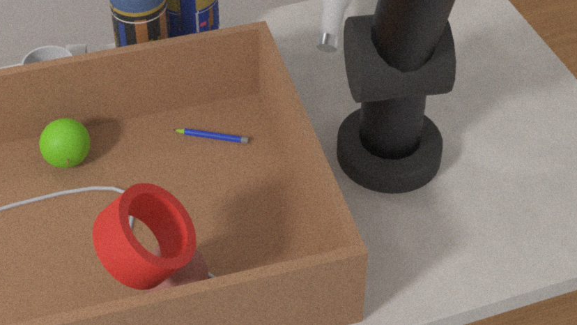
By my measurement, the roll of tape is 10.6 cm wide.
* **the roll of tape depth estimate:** 100.9 cm
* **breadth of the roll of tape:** 10.6 cm
